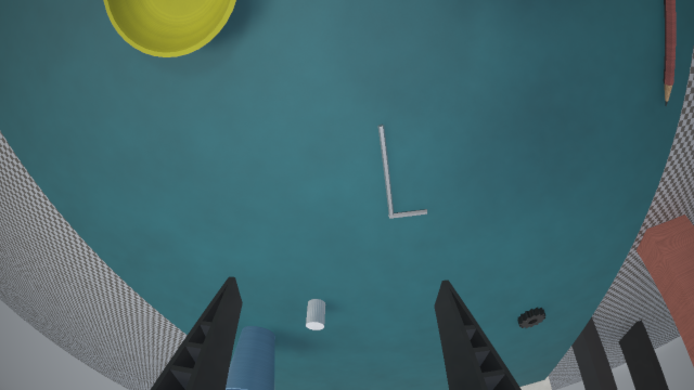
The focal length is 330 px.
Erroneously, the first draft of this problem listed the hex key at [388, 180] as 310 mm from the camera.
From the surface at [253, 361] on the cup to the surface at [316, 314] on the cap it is 115 mm.
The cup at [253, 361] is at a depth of 360 mm.
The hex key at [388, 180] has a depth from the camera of 238 mm.
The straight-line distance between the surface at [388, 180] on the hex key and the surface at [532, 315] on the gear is 308 mm.
